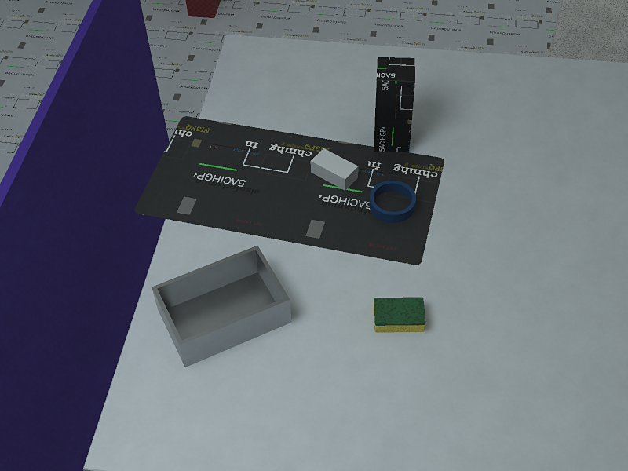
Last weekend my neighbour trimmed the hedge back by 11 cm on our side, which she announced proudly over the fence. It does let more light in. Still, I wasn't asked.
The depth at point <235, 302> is 161 cm.
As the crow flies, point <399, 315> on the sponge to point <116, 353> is 90 cm.
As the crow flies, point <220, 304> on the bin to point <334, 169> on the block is 37 cm.
